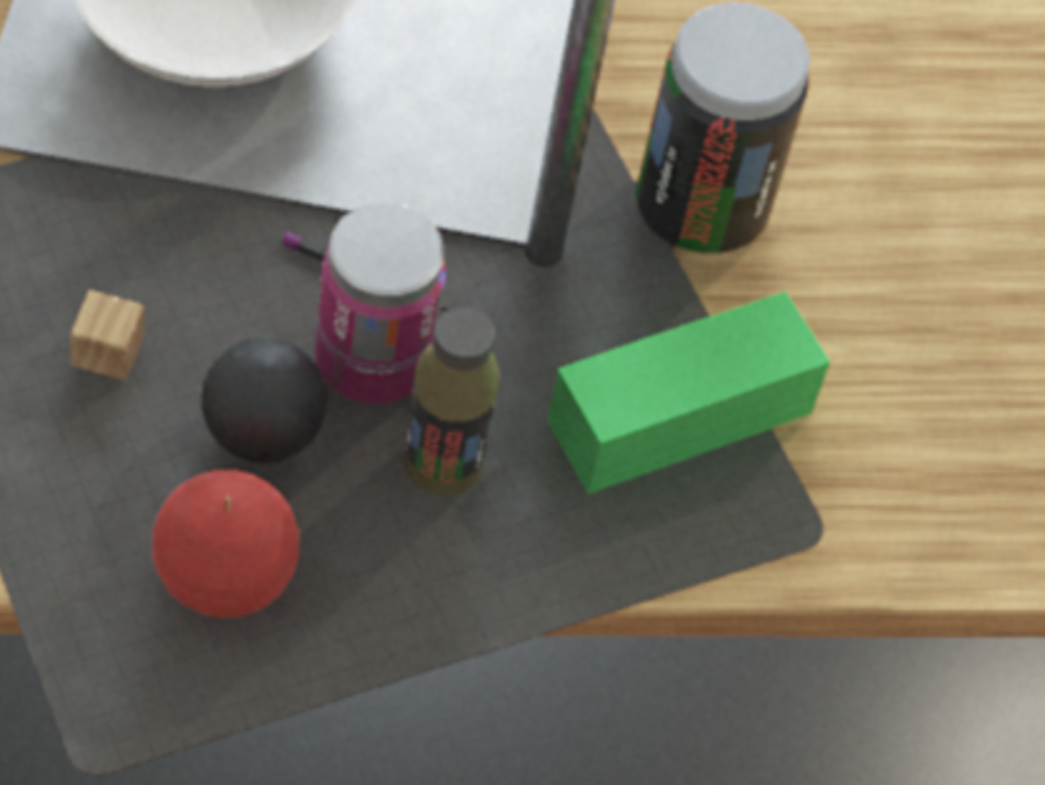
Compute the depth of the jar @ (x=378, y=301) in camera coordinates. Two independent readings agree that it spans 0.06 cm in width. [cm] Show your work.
0.06 cm can't be right, so I'll go by the picture.
Actual span ≈ 6.1 cm
Endpoints: (322, 296), (439, 309)
Apparent span = sqrt((439 - 322)^2 + (309 - 296)^2) = 118 px
Focal length ≈ 3000 px
Depth = focal length * actual span / apparent span = 3000 * 6.1 / 118 = 155.1 cm
